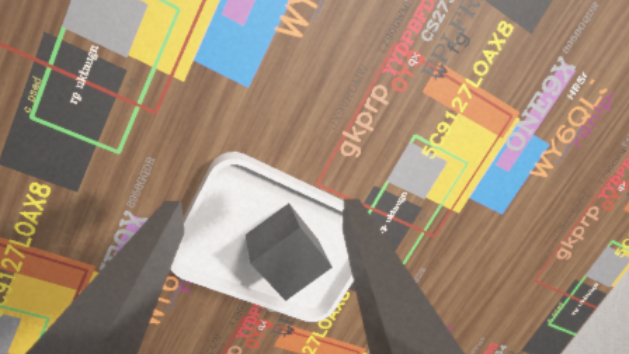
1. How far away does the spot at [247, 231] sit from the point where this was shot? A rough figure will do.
Approximately 26 cm
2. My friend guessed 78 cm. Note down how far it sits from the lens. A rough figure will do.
Approximately 26 cm
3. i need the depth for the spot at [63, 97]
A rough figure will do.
Approximately 21 cm
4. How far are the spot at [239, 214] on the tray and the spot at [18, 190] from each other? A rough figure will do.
Approximately 12 cm
